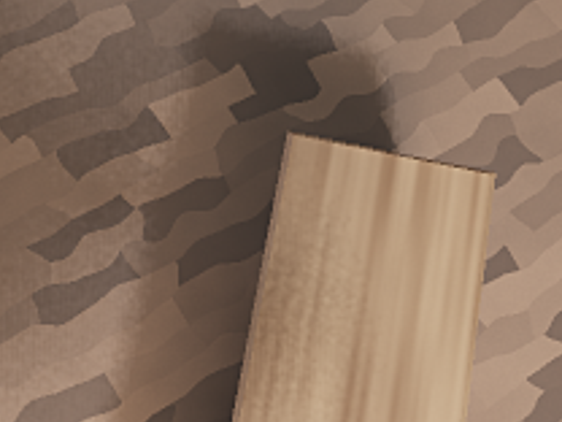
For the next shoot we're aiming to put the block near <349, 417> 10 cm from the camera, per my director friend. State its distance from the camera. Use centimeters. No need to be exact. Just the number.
20
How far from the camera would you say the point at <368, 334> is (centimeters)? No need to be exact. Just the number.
21
